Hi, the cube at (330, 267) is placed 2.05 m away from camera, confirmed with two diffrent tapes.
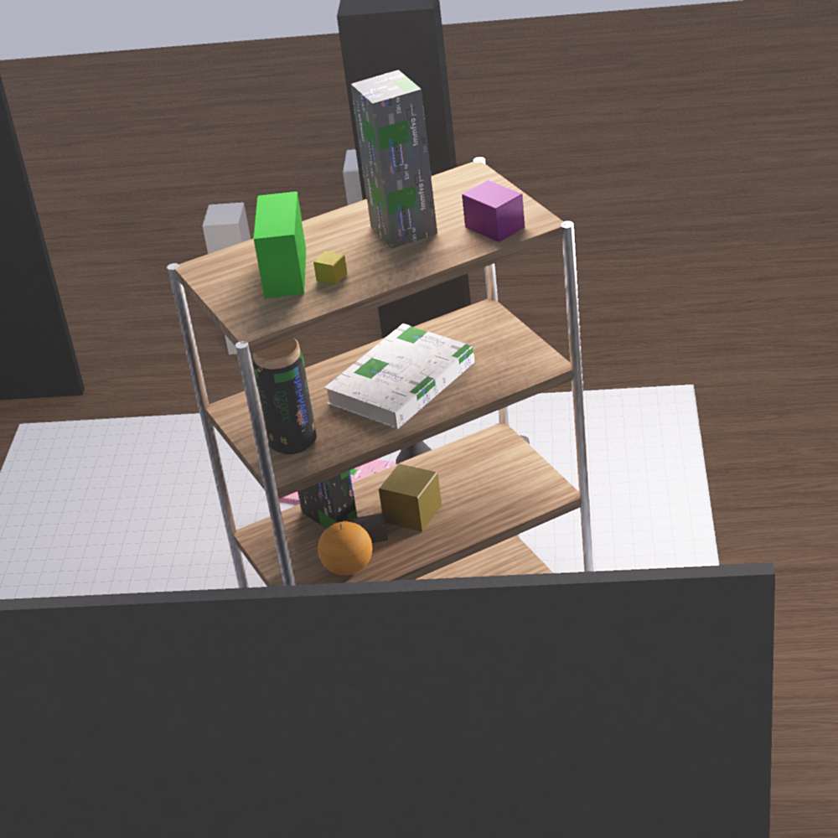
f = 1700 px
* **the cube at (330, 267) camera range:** 2.05 m
